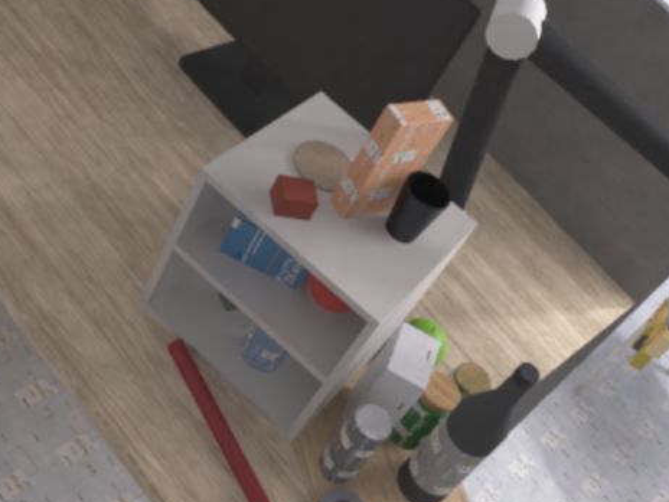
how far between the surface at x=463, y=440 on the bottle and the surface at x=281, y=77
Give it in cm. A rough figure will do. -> 75 cm
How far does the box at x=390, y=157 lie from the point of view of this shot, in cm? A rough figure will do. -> 126 cm
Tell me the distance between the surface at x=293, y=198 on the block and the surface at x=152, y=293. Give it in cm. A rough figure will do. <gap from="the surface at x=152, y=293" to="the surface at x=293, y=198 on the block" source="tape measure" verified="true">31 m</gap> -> About 31 cm, going by the photo. Is 31 m a typo?
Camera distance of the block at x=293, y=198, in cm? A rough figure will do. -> 127 cm
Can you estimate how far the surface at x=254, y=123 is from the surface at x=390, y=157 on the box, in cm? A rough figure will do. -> 61 cm
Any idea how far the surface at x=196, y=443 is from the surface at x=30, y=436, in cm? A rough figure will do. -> 84 cm
